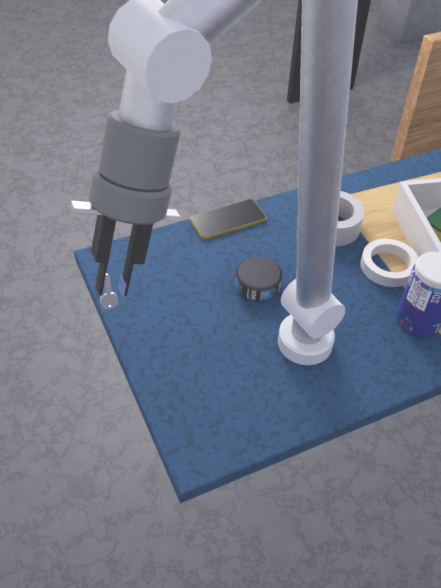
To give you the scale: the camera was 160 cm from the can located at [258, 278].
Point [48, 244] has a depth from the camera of 323.9 cm.
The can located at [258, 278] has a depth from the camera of 160 cm.
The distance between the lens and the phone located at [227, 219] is 179.9 cm.
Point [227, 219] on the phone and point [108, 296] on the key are 82.4 cm apart.
